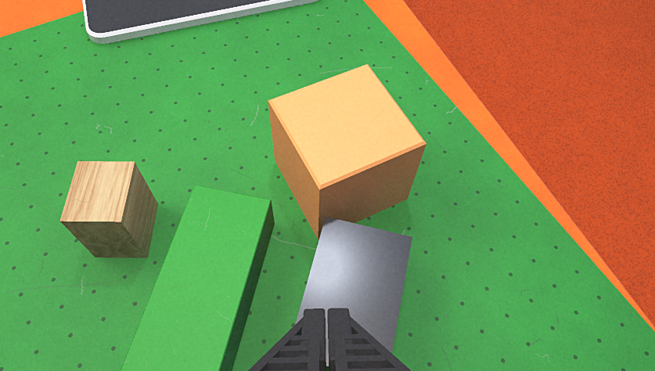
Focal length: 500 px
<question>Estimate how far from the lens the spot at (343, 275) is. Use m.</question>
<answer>0.204 m.</answer>
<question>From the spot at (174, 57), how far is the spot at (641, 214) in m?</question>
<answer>About 1.358 m, straight-line.</answer>
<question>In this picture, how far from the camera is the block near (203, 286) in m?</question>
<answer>Estimated at 0.204 m.</answer>
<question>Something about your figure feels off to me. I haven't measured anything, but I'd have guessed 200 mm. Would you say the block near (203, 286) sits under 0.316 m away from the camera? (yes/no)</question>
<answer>yes</answer>
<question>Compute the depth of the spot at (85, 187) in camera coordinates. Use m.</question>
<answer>0.211 m from the camera.</answer>
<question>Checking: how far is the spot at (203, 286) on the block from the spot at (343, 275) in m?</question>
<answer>It's about 0.058 m.</answer>
